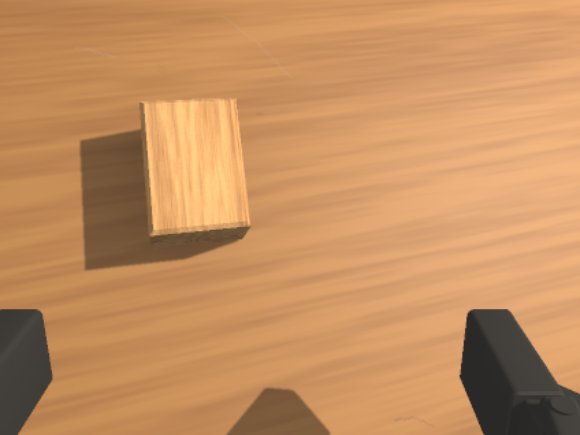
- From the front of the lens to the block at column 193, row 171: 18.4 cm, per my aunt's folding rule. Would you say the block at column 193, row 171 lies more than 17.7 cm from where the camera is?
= Yes.
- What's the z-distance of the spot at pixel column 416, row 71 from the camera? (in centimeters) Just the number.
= 24.1
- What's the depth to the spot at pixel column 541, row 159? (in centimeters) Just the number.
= 24.3
